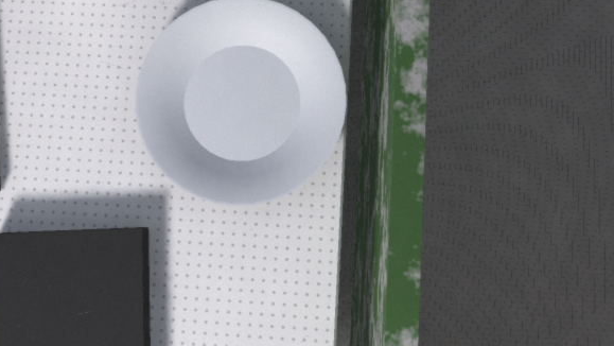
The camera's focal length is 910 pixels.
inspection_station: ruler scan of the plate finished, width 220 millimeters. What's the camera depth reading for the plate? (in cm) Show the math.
Physical size: about 22.0 cm (as stated)
Opposite edges: (165, 176), (314, 26)
Apparent size = sqrt((314 - 165)^2 + (176 - 26)^2) = 211 px
Depth = focal length * physical size / apparent size = 910 * 22.0 / 211 = 94.9 cm
